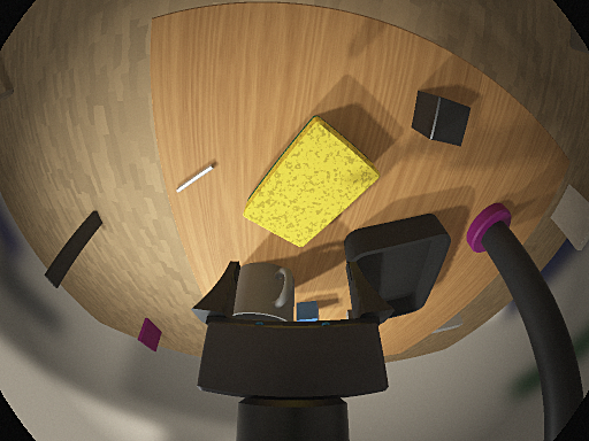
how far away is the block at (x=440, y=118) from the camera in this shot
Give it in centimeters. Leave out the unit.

12

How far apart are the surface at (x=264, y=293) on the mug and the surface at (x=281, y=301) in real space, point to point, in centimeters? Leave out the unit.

3

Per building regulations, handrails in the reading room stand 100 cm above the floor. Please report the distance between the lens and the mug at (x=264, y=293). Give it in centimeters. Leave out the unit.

25

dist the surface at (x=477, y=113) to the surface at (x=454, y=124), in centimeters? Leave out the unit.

7

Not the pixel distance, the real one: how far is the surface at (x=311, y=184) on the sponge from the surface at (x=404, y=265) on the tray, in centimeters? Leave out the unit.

22

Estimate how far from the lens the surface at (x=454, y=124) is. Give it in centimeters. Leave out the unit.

12

